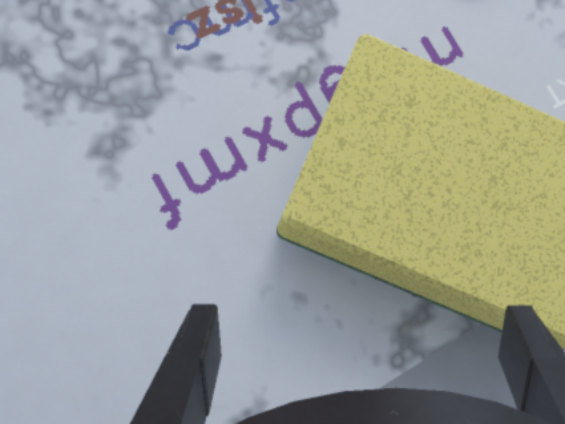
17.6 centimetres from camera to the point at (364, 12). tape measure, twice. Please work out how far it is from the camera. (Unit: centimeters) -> The camera is 17.6 cm from the point at (364, 12).
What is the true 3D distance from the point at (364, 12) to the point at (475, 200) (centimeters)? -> I get 6.7 cm.
